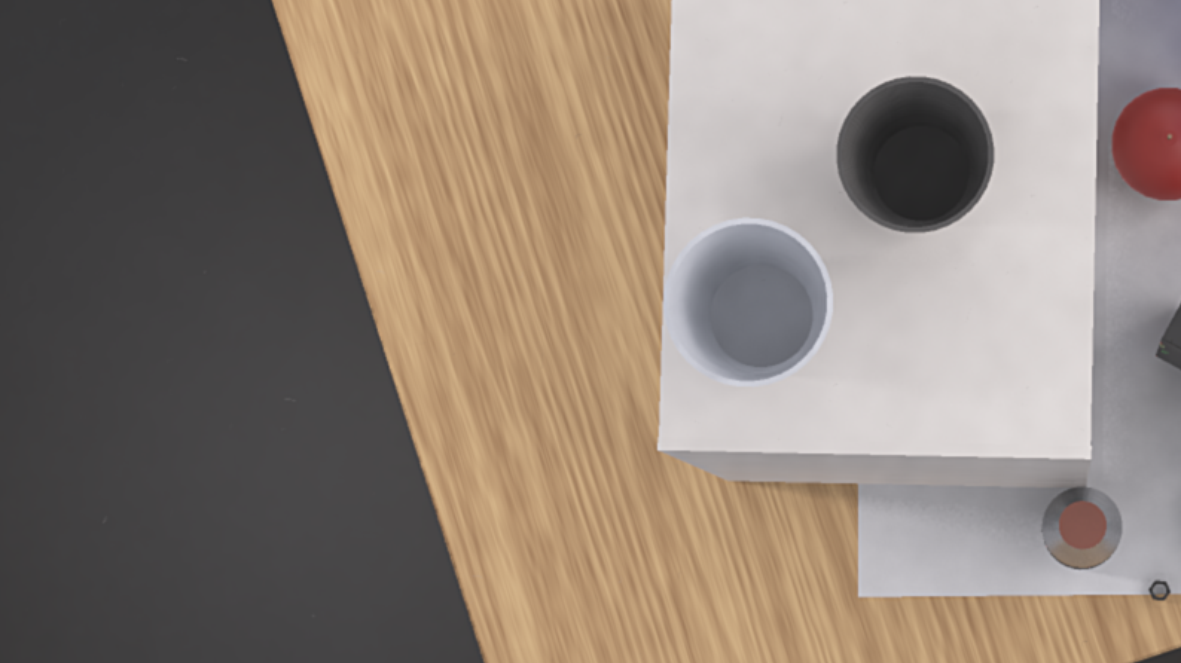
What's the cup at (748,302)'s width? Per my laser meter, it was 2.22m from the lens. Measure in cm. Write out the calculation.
Distance = 222.0 cm (given)
Edges: (664, 302), (832, 302)
Apparent size = 832 - 664 = 168 px
Focal length ~ 4160 px
Physical size = distance * apparent size / focal length = 222.0 * 168 / 4160 = 9.0 cm
